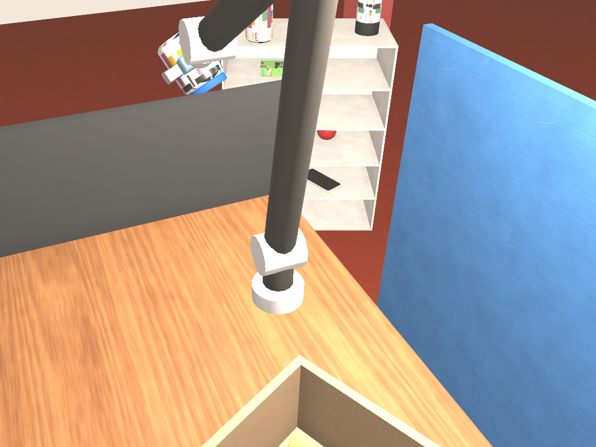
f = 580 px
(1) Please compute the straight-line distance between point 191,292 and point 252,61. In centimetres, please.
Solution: 131.9
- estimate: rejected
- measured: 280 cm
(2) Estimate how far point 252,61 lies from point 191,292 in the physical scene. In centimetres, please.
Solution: 280
